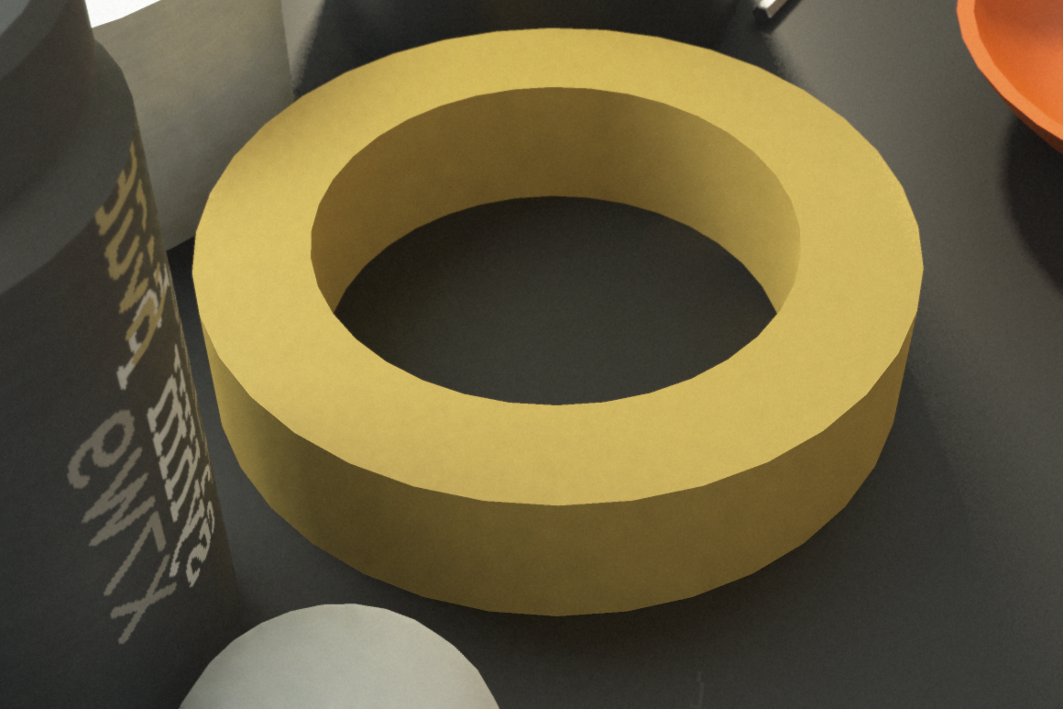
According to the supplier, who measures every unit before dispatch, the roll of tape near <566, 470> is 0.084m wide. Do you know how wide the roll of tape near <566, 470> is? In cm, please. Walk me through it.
Real size ≈ 8.4 cm (as stated)
No estimate is needed, so the answer is 8.4 cm.
